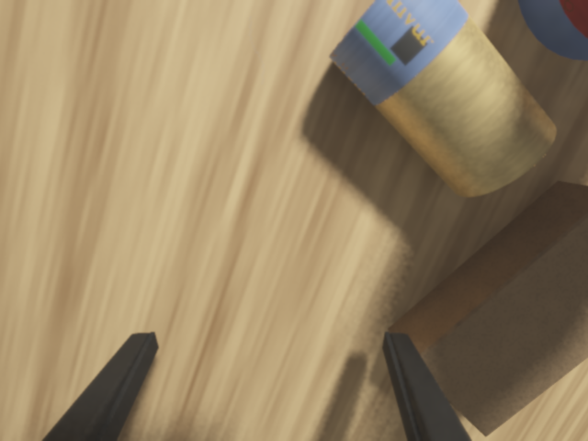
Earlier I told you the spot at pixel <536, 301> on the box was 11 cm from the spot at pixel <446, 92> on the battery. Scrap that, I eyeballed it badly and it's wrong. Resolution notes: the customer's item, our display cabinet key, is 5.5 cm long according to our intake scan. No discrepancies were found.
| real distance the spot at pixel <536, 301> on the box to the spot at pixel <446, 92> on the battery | 7.8 cm. |
